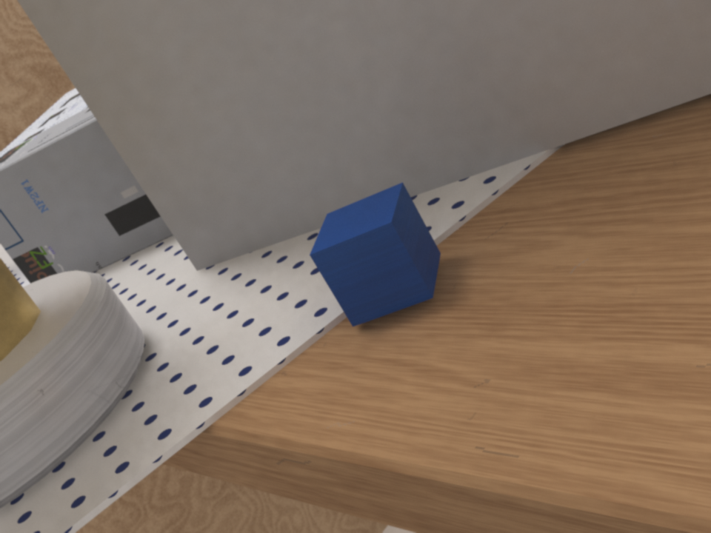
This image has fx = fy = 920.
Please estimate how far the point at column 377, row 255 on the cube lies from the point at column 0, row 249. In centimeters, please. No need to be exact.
50
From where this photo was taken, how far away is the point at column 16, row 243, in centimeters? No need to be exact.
50
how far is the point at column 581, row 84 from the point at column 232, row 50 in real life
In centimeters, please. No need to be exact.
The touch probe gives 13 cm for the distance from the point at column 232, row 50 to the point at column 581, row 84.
13
